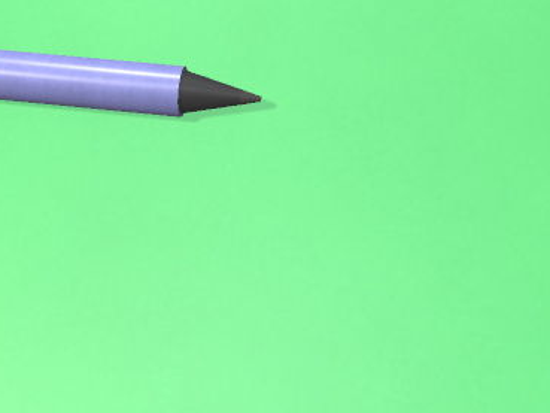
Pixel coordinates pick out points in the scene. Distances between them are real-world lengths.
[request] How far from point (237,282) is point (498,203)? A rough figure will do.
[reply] 4 centimetres.
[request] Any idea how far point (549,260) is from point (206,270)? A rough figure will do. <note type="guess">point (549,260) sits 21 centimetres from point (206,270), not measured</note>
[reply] 5 centimetres.
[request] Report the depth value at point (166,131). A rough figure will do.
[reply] 14 centimetres.
